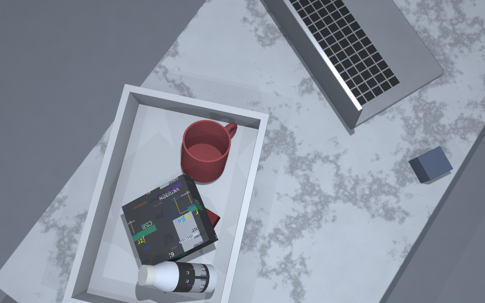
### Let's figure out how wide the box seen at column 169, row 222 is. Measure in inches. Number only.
4.9

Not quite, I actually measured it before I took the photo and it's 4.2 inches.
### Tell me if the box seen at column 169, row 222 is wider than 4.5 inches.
No.

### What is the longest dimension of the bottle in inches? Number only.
4.2

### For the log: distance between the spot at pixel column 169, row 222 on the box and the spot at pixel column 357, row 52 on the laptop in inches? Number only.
16.2

